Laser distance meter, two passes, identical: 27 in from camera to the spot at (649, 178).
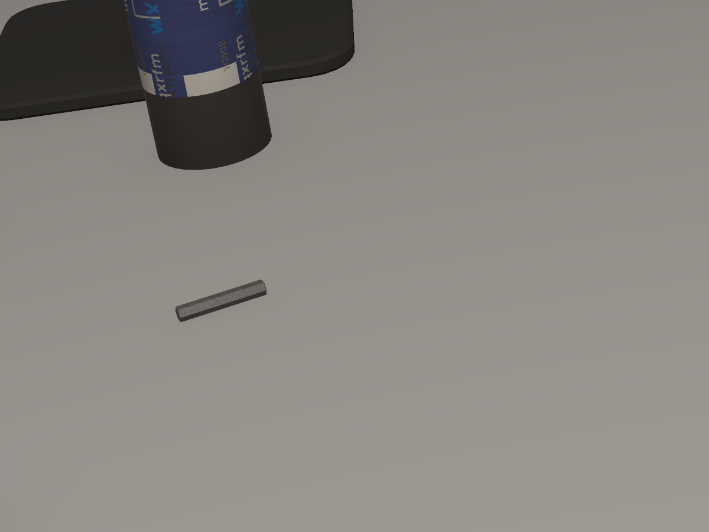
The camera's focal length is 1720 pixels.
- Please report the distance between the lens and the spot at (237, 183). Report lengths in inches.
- 29.1 in.
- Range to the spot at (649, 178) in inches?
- 27 in.
